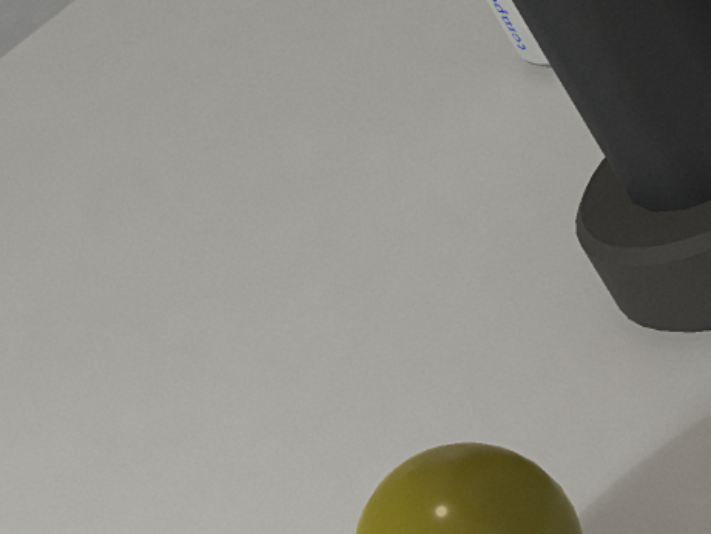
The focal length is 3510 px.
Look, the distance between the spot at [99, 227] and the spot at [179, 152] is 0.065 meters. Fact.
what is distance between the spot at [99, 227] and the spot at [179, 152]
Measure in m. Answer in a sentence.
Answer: The direct distance between the spot at [99, 227] and the spot at [179, 152] works out to 0.065 meters.
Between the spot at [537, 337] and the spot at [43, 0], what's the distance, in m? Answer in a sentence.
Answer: A straight line from the spot at [537, 337] to the spot at [43, 0] would be 4.064 meters long.
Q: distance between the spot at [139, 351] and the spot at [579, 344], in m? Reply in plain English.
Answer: Straight-line distance, the spot at [139, 351] to the spot at [579, 344]: 0.304 meters.
